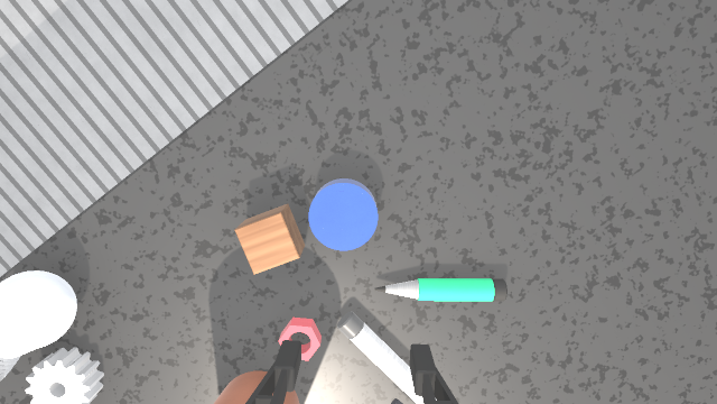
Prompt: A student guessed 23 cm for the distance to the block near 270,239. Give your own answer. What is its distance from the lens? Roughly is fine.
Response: 30 cm

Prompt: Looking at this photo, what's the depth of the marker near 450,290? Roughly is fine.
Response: 32 cm

